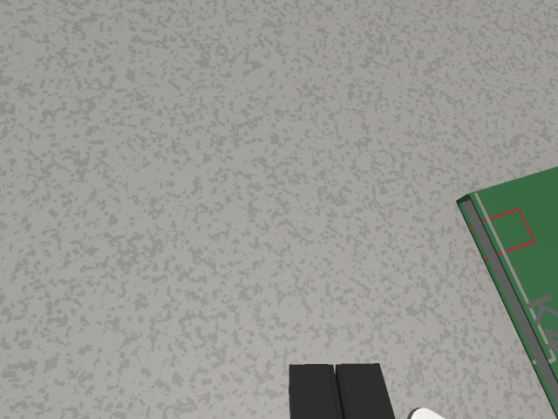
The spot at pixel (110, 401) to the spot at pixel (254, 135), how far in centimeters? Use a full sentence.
From the spot at pixel (110, 401) to the spot at pixel (254, 135) it is 12.2 cm.
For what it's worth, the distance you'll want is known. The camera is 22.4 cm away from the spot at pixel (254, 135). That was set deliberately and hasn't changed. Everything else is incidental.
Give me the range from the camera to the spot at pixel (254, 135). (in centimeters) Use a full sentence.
Relative to the camera, the spot at pixel (254, 135) sits at a depth of 22.4 cm.
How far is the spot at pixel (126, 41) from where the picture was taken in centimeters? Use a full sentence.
Measured from the camera, the spot at pixel (126, 41) is 22.4 cm away.
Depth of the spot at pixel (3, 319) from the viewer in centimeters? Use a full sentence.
The camera sees the spot at pixel (3, 319) at a depth of 17.5 cm.
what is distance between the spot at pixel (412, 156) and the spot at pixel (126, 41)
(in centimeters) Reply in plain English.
Straight-line distance, the spot at pixel (412, 156) to the spot at pixel (126, 41): 14.4 cm.
